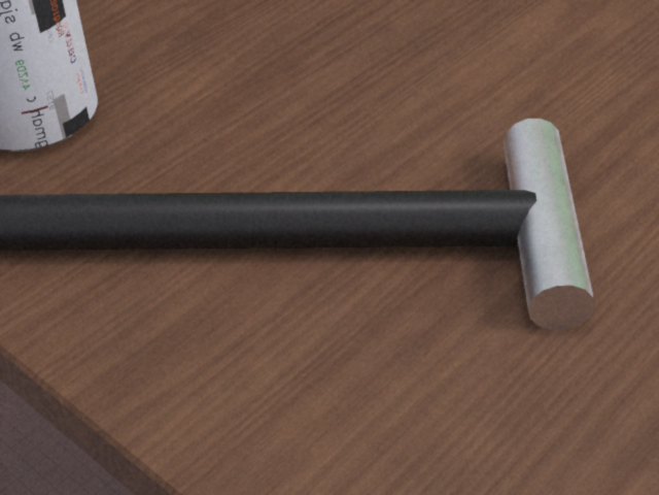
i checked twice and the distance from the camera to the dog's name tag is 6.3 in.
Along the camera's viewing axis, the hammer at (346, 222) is 18.7 in out.
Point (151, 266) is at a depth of 19.3 in.
